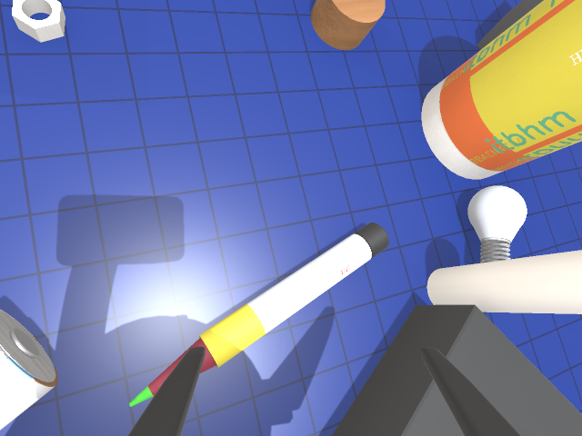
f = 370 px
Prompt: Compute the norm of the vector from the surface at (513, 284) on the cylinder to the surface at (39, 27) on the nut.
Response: Straight-line distance, the surface at (513, 284) on the cylinder to the surface at (39, 27) on the nut: 21 centimeters.

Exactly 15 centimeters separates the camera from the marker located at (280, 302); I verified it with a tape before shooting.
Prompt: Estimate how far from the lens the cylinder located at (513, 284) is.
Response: In camera coordinates, the cylinder located at (513, 284) has a depth of 14.5 centimeters.

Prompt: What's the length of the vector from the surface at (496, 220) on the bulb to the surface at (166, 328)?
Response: The segment joining the surface at (496, 220) on the bulb and the surface at (166, 328) has a length of 16.4 centimeters.

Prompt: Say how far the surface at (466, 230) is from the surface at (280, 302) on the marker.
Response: The distance from the surface at (280, 302) on the marker to the surface at (466, 230) is 12.1 centimeters.

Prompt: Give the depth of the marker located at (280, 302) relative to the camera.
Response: The distance from the camera to the marker located at (280, 302) is 15 centimeters.

